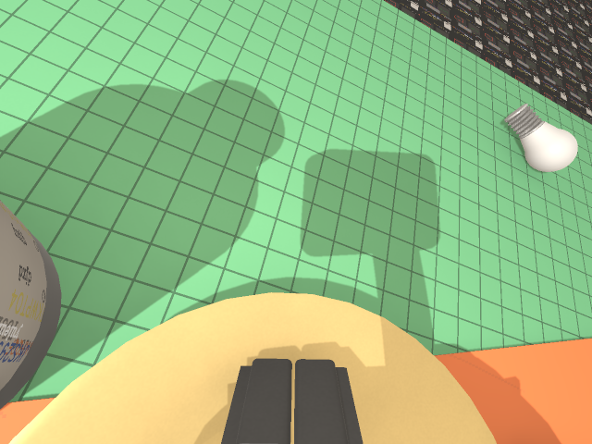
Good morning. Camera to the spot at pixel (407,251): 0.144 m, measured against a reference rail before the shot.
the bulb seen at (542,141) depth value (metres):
0.184
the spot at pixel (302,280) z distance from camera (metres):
0.122
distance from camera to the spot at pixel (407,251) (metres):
0.144
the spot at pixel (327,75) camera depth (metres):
0.165
